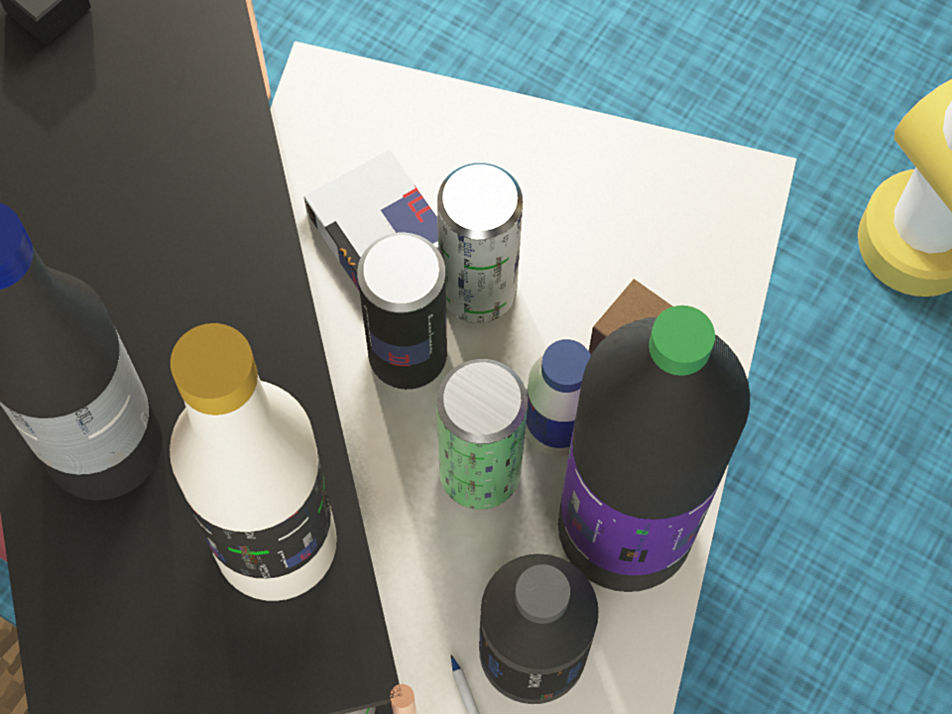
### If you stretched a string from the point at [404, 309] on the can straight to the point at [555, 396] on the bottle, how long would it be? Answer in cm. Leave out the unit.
10.8

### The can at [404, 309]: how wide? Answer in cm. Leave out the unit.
5.1

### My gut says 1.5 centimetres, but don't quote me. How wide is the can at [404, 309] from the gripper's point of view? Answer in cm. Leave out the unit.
5.1

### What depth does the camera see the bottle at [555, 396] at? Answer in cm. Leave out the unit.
103.6

